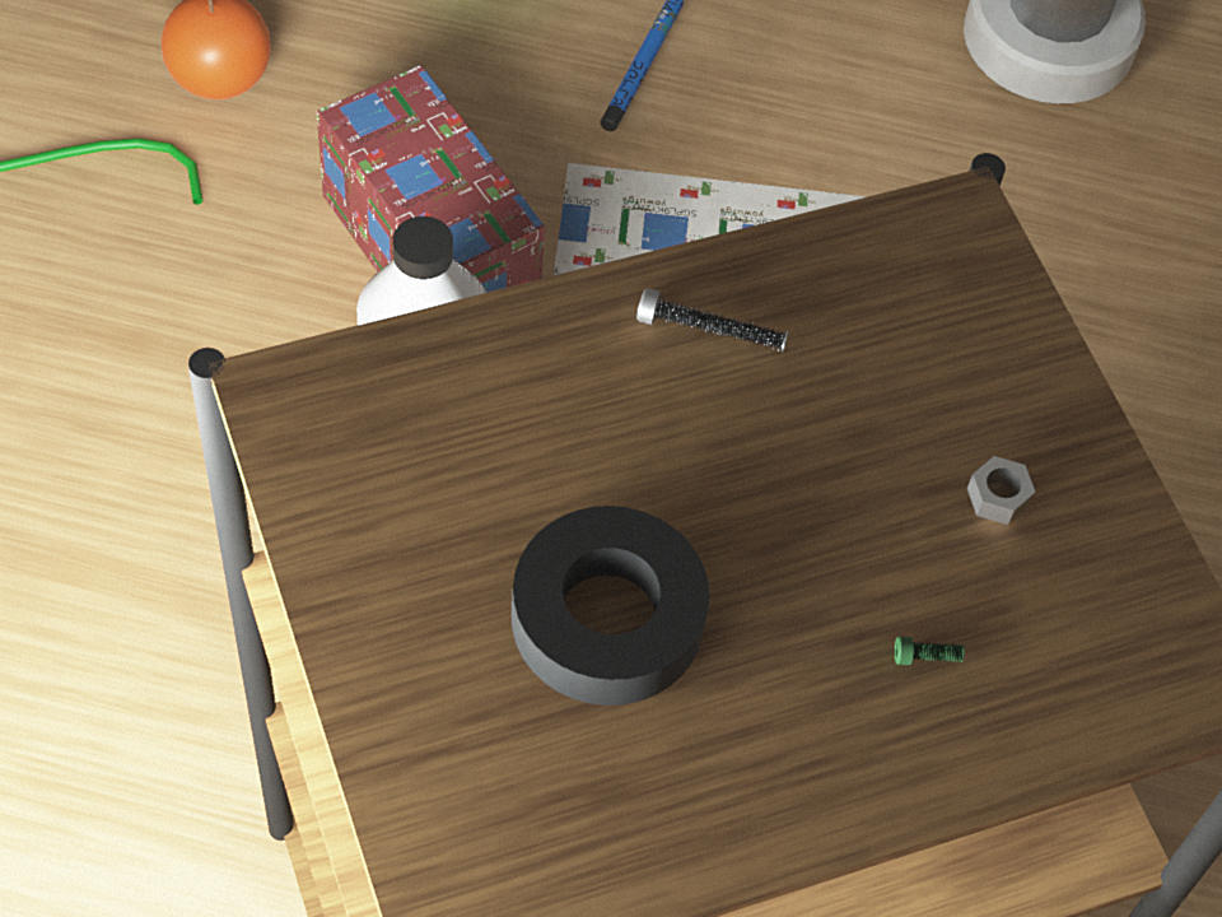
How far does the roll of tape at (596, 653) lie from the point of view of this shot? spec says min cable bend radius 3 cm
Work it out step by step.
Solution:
Physical size ≈ 6.4 cm
Endpoints: (512, 605), (708, 605)
Size in the image = 708 - 512 = 196 px
Focal length ≈ 2270 px
Distance from the camera = focal length × physical size / size in the image = 2270 × 6.4 / 196 = 74.1 cm
